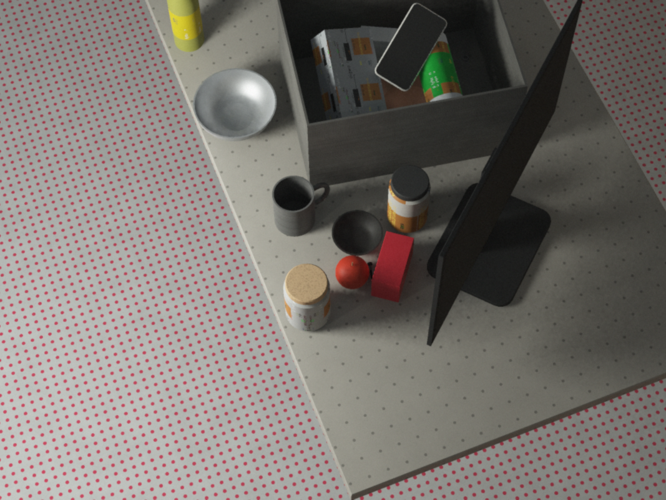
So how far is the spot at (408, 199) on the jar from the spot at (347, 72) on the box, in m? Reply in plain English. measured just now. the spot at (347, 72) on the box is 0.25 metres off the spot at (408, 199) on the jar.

Straight-line distance, the spot at (408, 199) on the jar to the spot at (347, 72) on the box: 0.25 metres.

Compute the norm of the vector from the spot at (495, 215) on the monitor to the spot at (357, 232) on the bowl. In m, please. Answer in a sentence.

A string stretched from the spot at (495, 215) on the monitor to the spot at (357, 232) on the bowl would measure 0.27 metres.

